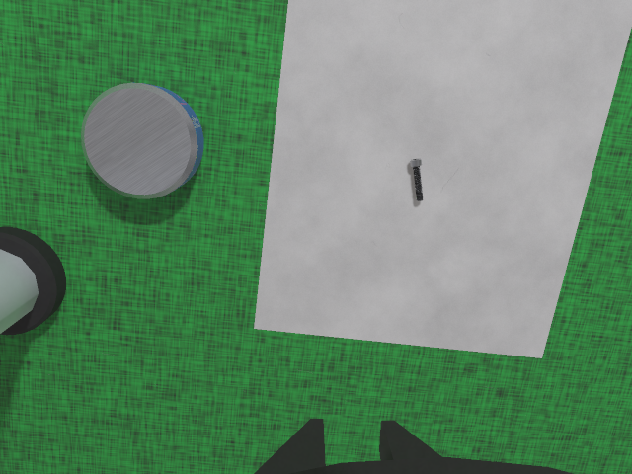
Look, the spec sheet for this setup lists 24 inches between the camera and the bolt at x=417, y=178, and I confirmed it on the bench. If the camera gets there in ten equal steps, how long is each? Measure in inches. 2.4 inches
